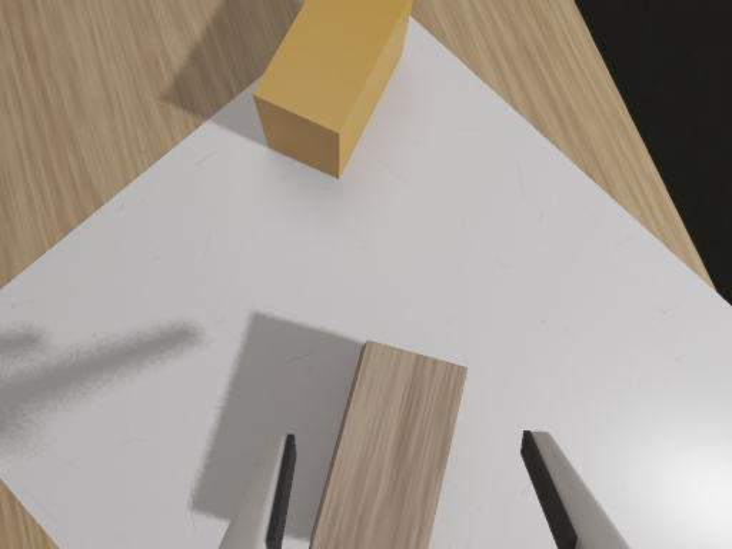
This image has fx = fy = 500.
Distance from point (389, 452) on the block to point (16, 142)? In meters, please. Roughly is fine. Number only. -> 0.24
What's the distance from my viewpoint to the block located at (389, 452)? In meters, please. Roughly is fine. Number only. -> 0.19
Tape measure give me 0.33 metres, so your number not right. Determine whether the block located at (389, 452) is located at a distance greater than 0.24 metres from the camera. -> Yes.
